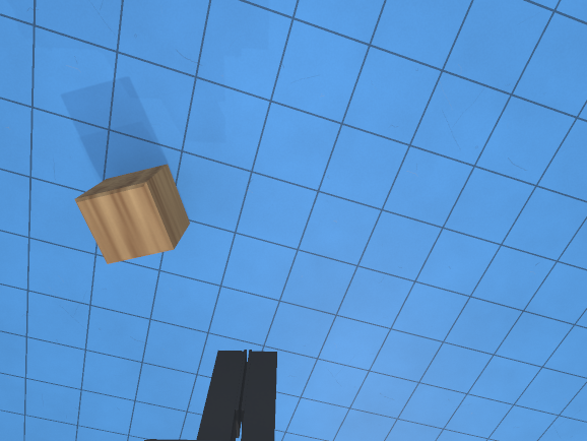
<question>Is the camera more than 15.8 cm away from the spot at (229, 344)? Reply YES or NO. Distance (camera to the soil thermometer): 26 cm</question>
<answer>YES</answer>
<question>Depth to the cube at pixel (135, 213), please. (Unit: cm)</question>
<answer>~16.5 cm</answer>
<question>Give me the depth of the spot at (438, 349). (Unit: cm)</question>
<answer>~23.9 cm</answer>
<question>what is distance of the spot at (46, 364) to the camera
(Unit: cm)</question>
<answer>~24.1 cm</answer>
